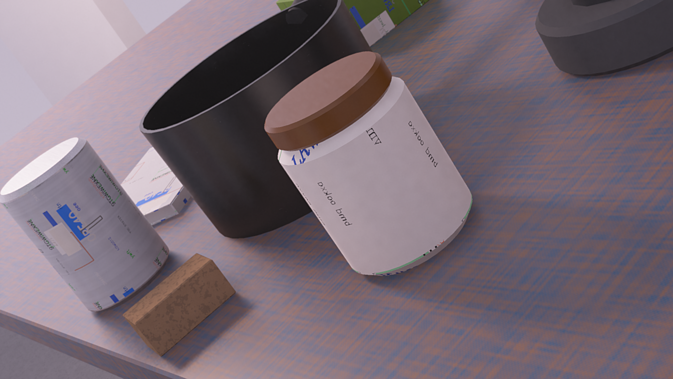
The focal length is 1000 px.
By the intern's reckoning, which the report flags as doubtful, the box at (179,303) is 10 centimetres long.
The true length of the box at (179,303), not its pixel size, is 6.2 centimetres.
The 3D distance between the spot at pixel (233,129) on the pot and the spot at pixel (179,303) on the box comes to 11.6 centimetres.
